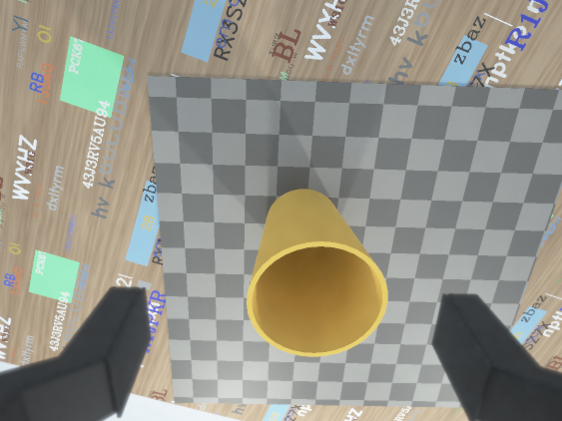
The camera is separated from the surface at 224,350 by 15.4 in.
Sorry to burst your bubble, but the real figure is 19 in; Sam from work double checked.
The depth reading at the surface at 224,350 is 19 in.
